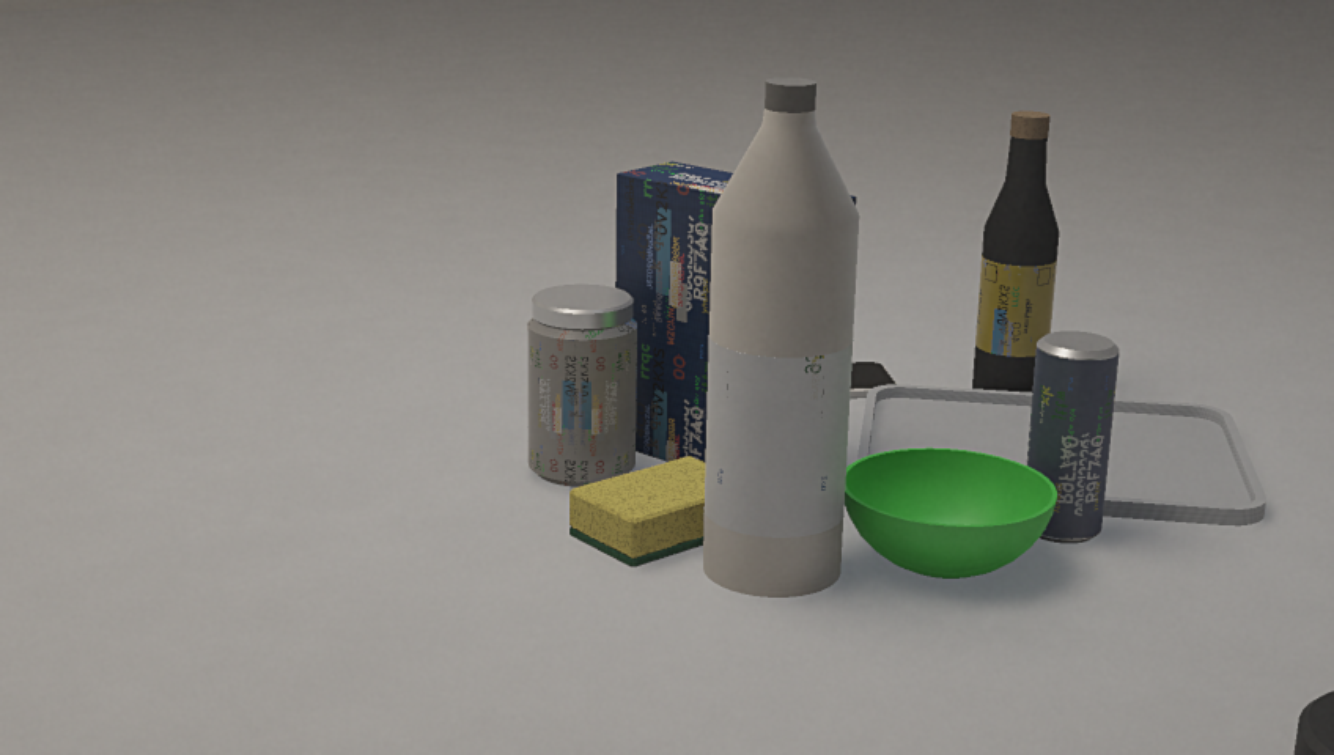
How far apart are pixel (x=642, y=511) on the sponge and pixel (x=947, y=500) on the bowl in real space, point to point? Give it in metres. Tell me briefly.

roughly 0.214m

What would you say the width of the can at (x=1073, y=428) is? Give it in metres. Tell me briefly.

About 0.051m.

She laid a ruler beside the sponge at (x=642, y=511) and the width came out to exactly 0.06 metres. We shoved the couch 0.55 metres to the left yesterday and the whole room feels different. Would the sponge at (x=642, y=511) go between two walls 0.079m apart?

yes

